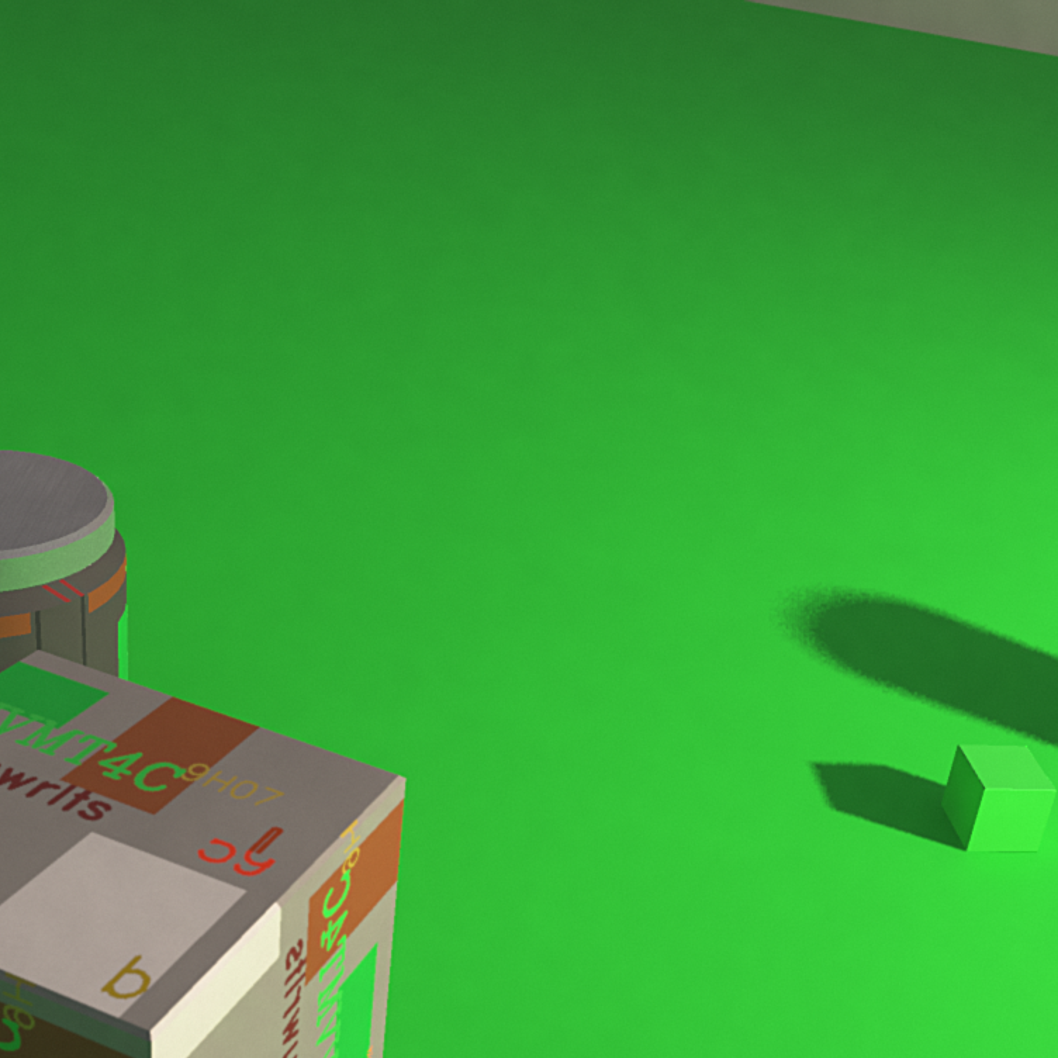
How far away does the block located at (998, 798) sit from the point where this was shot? 56.3 centimetres
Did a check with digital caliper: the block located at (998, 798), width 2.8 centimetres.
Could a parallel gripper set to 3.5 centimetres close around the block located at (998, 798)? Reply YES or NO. YES
